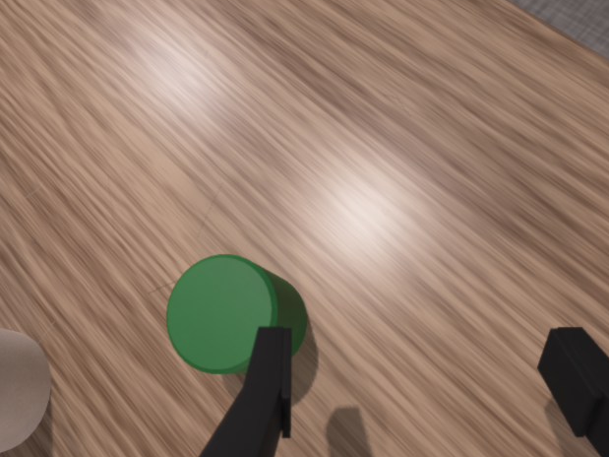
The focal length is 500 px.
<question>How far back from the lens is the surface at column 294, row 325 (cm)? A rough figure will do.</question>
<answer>About 17 centimeters.</answer>
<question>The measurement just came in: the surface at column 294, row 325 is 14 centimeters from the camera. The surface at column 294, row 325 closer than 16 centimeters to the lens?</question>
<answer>Yep.</answer>
